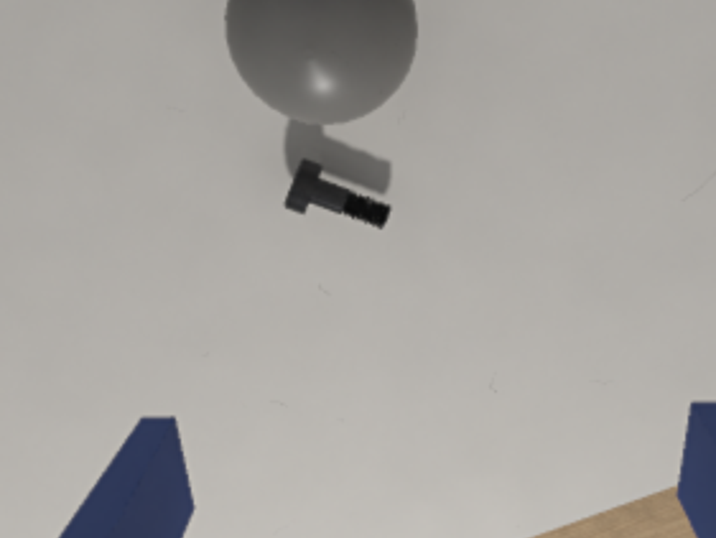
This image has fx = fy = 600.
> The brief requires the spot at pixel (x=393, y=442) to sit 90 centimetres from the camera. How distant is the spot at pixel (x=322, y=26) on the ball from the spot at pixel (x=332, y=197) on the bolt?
6.3 centimetres.
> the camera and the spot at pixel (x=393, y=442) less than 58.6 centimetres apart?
Yes.
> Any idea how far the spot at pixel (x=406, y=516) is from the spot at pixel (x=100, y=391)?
13.1 centimetres.
